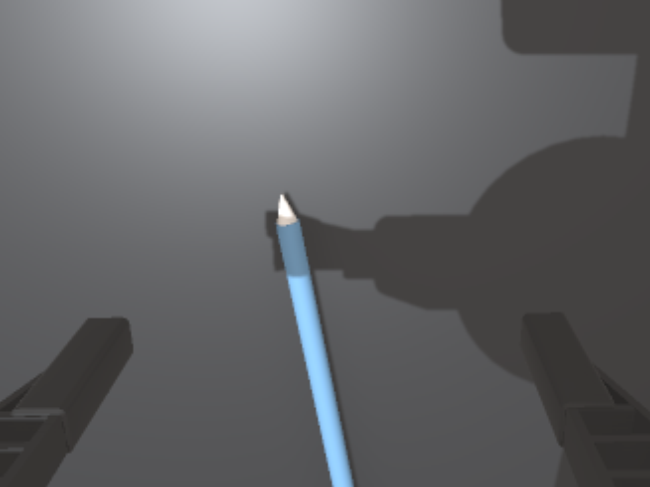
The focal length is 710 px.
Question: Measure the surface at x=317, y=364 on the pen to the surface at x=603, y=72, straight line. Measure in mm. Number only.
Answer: 130

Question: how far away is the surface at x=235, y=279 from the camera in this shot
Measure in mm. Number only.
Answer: 241

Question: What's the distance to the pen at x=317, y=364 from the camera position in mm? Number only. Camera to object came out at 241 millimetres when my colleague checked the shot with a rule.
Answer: 241

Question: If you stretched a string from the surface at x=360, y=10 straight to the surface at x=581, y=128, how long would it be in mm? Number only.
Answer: 75

